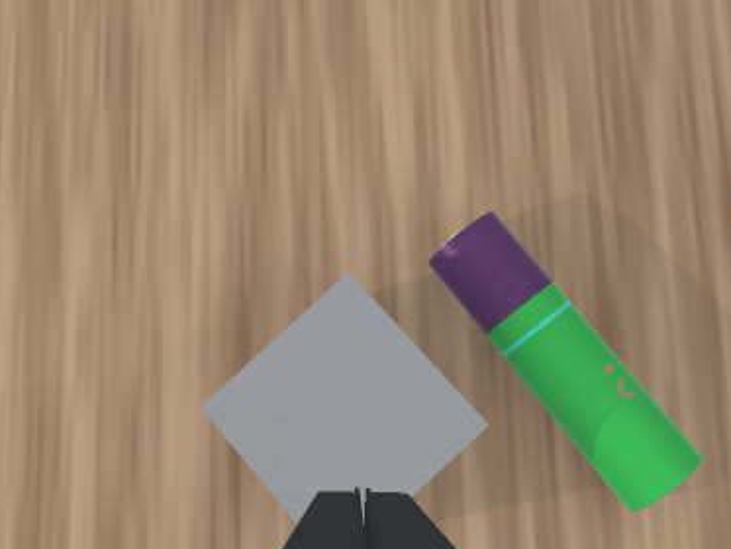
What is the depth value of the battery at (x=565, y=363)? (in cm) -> 19 cm
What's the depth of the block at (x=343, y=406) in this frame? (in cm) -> 17.2 cm
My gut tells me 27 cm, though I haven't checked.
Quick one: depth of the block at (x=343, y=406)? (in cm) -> 17.2 cm
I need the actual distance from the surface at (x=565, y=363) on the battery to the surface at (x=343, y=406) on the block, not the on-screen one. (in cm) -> 4.8 cm
